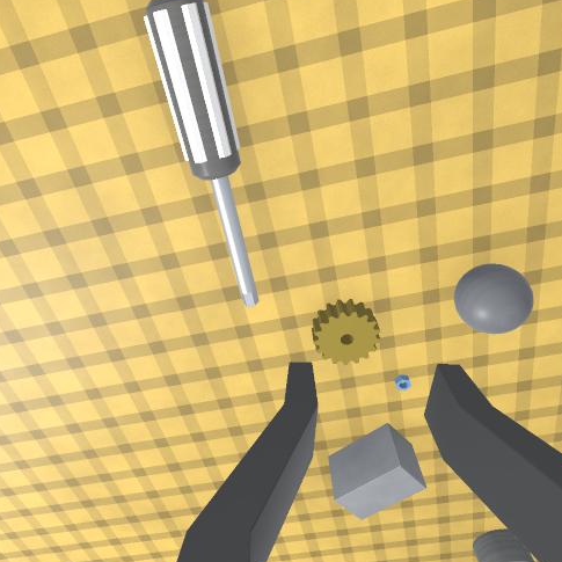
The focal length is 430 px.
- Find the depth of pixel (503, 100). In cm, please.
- 21.3 cm.
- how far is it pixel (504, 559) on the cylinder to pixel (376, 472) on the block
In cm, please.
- 17.9 cm.
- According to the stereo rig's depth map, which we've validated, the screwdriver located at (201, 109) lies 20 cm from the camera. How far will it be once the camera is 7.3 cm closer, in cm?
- 12.7 cm.
